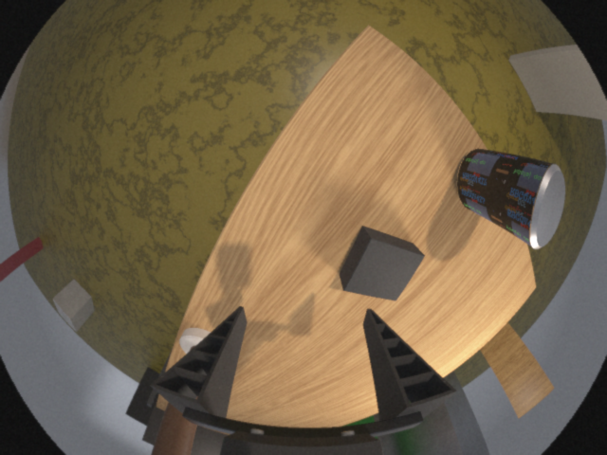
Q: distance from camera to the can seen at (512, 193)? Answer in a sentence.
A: That's 3.9 inches.
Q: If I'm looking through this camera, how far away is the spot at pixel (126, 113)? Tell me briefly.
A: Estimated at 25.5 inches.
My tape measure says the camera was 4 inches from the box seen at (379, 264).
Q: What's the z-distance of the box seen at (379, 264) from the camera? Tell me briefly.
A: From what you told me, 4 inches.
